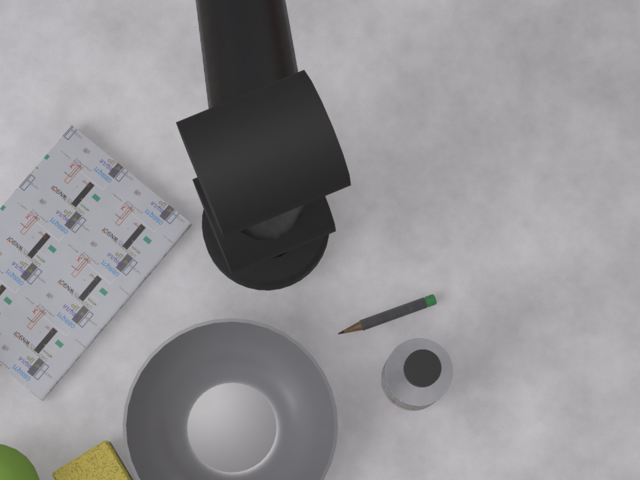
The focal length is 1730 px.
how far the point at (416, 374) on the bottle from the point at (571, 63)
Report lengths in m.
0.35 metres

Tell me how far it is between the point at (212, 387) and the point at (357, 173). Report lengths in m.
0.23 metres

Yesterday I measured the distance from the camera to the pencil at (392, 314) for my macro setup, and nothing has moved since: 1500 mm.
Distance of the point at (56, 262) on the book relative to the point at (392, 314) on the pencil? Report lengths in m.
0.29 metres

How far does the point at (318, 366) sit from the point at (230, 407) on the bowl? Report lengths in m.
0.09 metres

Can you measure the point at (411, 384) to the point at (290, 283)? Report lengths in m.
0.16 metres

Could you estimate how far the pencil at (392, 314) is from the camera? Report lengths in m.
1.5 metres

